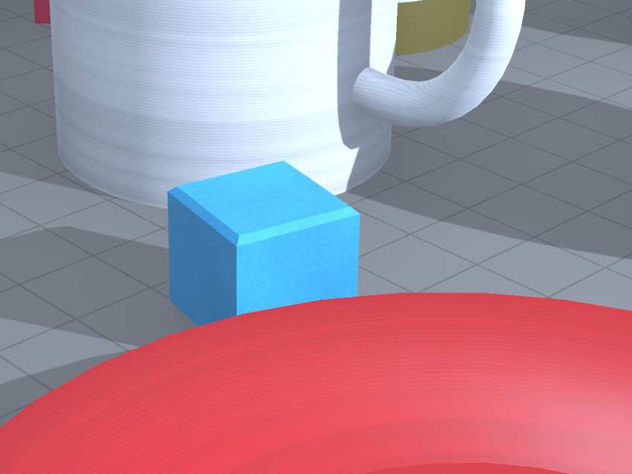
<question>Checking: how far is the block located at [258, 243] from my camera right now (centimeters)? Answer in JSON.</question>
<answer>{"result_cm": 29.5}</answer>
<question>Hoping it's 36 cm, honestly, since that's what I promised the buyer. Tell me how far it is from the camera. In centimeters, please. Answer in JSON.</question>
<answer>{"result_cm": 29.5}</answer>
